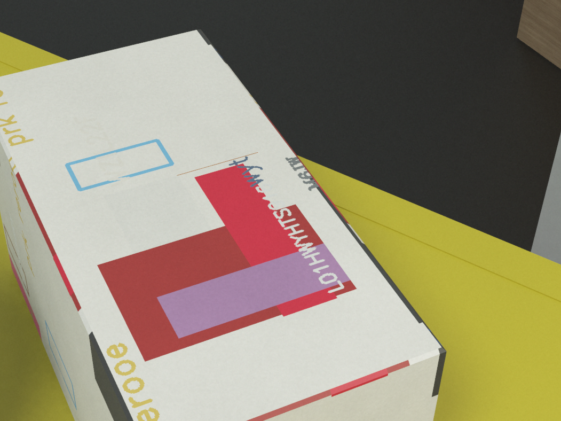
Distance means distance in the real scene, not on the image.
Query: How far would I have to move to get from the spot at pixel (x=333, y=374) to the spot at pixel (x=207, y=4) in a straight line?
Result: 270.3 centimetres
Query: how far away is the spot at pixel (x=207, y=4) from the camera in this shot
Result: 284.1 centimetres
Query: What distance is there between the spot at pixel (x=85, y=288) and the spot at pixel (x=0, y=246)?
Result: 11.6 centimetres
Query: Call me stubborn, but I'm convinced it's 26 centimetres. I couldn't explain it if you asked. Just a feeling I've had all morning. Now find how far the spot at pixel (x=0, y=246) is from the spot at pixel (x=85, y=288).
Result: 11.6 centimetres
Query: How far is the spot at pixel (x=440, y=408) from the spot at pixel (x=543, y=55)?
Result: 251.6 centimetres
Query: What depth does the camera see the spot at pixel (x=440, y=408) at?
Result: 28.9 centimetres
